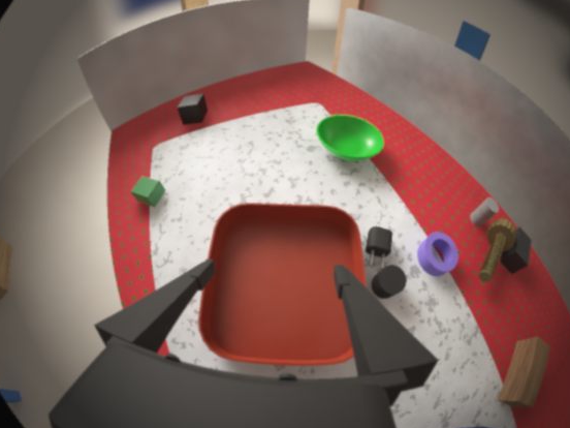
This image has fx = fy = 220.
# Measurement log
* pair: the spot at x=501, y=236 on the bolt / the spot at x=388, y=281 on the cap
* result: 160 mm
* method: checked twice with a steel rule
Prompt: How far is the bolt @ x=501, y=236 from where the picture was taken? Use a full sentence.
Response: Measured from the camera, the bolt @ x=501, y=236 is 159 mm away.

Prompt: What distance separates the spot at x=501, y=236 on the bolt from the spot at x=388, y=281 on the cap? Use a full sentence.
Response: The vector from the spot at x=501, y=236 on the bolt to the spot at x=388, y=281 on the cap has a length of 160 mm.

